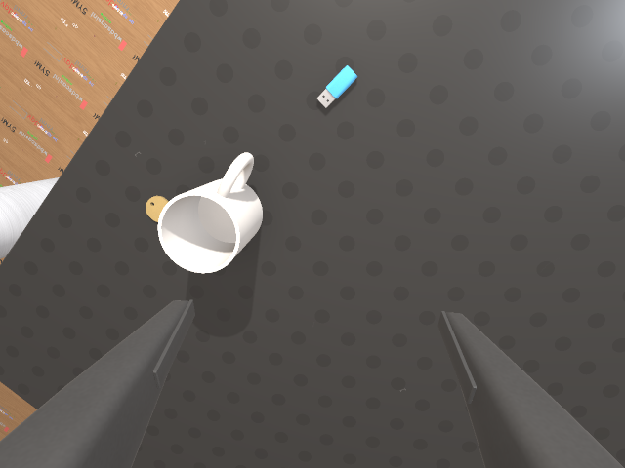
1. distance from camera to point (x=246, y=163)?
30.4 centimeters.
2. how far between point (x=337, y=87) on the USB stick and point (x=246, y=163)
10.7 centimeters.
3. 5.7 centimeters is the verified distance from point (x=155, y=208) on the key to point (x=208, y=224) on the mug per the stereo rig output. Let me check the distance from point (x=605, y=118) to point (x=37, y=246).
57.3 centimeters.
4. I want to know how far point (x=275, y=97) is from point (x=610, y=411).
47.4 centimeters.
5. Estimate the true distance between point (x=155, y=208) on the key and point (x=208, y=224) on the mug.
5.7 centimeters.
